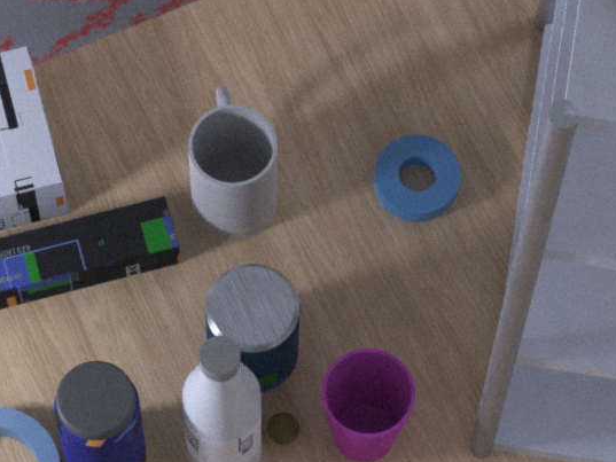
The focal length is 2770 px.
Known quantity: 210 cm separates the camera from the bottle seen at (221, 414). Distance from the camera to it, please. It's 210 cm away.
